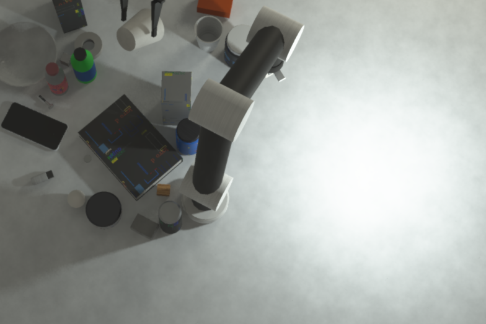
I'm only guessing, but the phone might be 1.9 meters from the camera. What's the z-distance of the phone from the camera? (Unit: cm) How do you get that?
Physical span ≈ 15.3 cm
Endpoints: (6, 114), (62, 138)
Apparent span = sqrt((62 - 6)^2 + (138 - 114)^2) = 61 px
Focal length ≈ 980 px
Depth = focal length * physical span / apparent span = 980 * 15.3 / 61 = 245.8 cm
